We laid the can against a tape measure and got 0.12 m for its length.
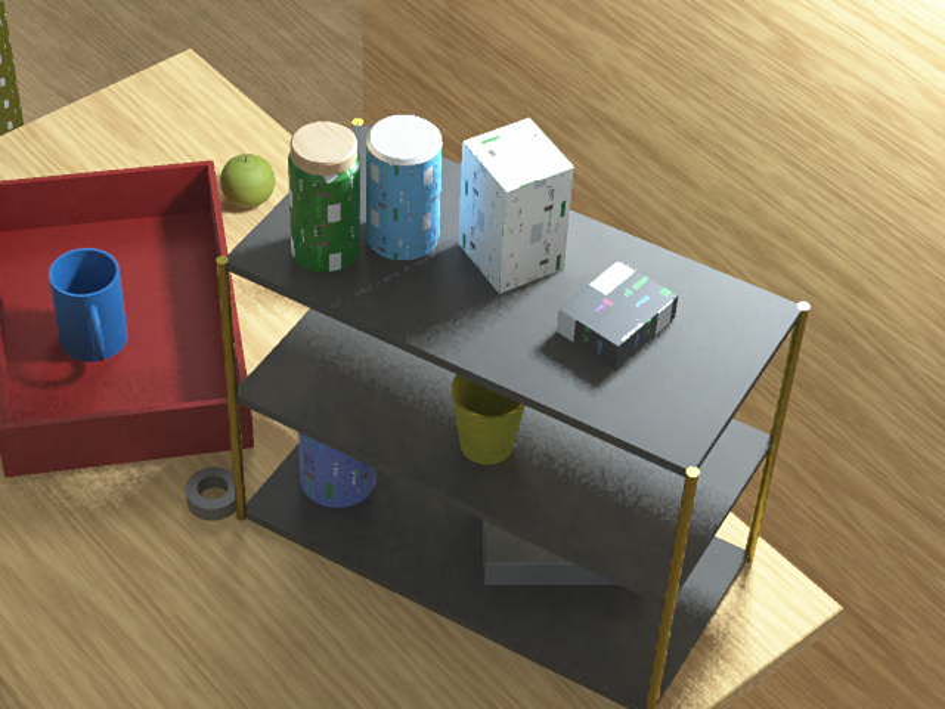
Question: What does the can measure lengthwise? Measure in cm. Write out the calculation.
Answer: True size ≈ 12.0 cm, as given
So the length is 12.0 cm.
